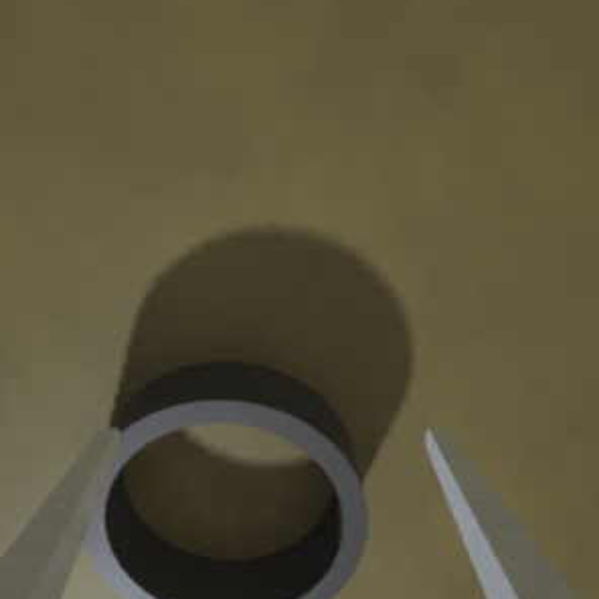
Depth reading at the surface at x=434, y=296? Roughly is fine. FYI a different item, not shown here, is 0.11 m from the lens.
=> The camera is 0.19 m from the surface at x=434, y=296.
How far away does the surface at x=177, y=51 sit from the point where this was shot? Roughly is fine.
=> The depth is 0.15 m.
